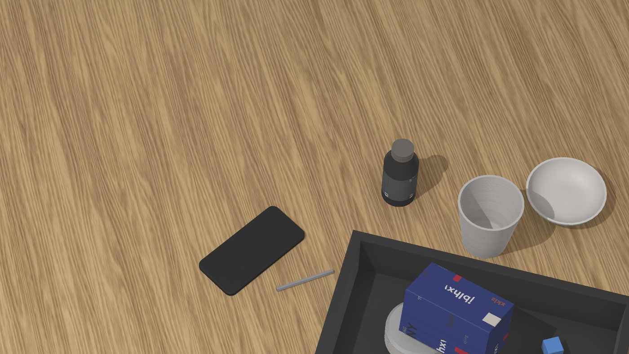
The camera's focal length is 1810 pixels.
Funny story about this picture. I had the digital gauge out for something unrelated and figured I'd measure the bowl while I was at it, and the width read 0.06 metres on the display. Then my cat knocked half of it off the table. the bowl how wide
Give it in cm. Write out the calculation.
Physical size ≈ 6.0 cm (given)
No estimate is needed, so the answer is 6.0 cm.
